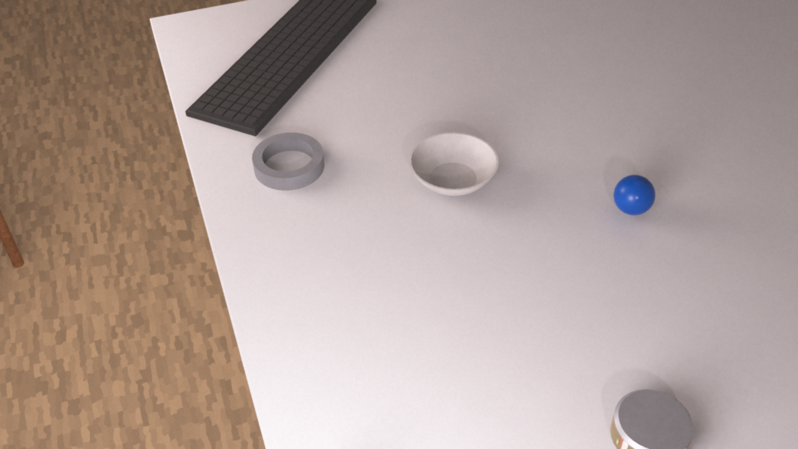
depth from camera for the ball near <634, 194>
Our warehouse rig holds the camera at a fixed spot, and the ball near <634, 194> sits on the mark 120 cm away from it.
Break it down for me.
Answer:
Depth = 120.0 cm (as stated)
There's nothing to calculate: the depth is 120.0 cm.
